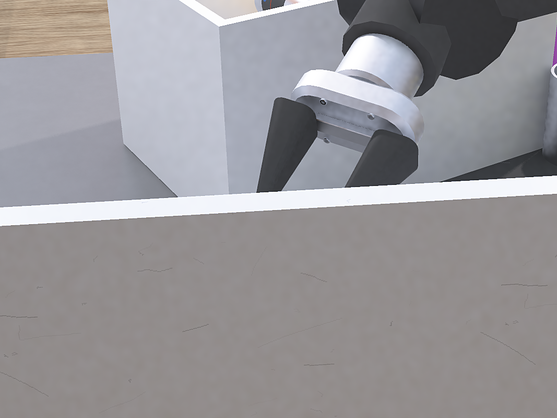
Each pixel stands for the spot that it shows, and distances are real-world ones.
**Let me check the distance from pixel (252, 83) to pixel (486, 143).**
approx 11.9 inches

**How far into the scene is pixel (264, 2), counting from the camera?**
Maybe 42.4 inches.

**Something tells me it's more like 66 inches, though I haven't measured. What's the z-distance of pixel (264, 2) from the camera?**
42.4 inches, roughly.

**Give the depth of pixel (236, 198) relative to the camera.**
23.5 inches from the camera.

